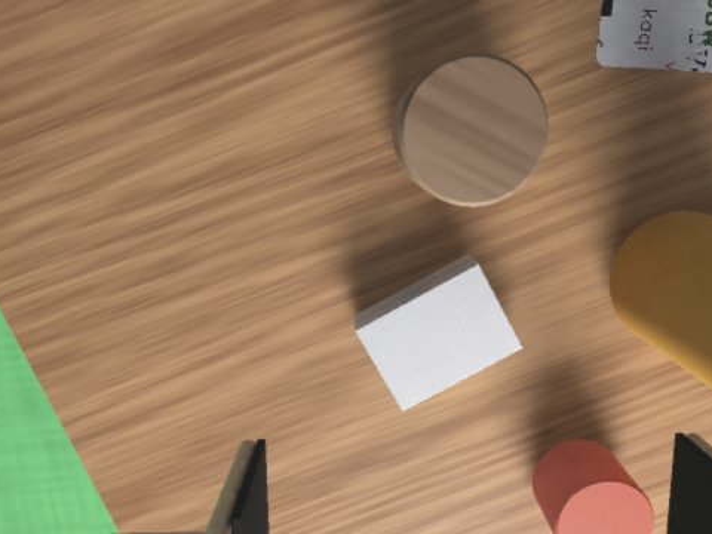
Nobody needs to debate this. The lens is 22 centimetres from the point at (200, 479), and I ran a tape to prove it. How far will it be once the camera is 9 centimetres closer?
13 centimetres
